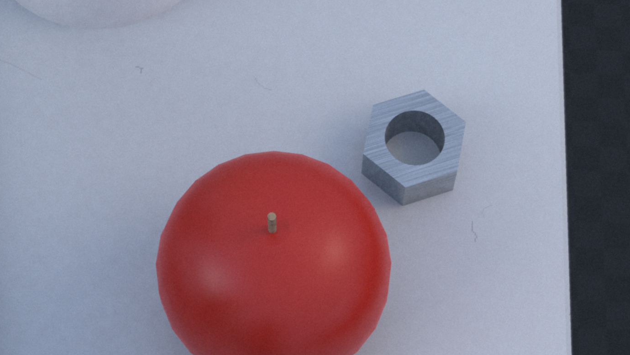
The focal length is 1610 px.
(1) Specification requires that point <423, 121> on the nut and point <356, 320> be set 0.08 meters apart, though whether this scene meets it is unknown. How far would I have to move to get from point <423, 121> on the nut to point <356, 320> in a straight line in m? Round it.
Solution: 0.1
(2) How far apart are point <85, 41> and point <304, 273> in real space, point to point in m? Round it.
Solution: 0.15
